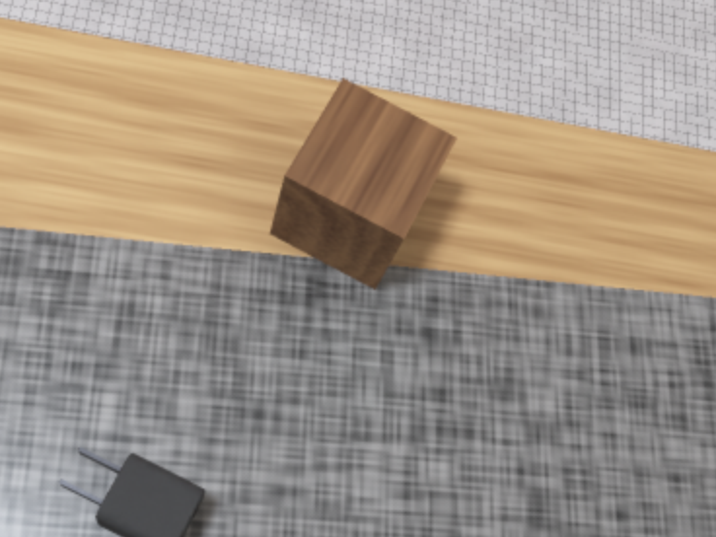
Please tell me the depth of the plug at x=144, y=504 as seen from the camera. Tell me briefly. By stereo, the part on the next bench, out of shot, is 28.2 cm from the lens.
Roughly 30.9 cm from the viewpoint.

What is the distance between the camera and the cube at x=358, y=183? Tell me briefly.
Maybe 34.5 cm.

